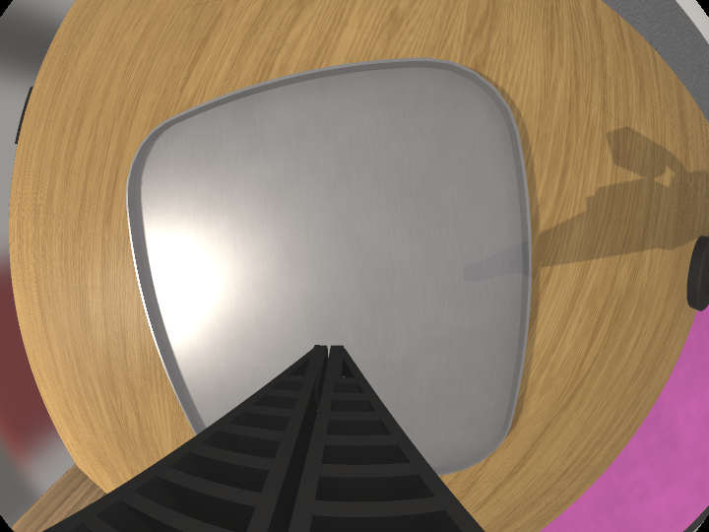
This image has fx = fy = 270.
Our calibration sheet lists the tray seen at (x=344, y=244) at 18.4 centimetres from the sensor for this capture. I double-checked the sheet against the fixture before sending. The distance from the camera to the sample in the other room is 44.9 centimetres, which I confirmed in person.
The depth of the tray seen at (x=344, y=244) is 18.4 centimetres.
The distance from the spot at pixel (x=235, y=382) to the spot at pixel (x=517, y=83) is 35.3 centimetres.
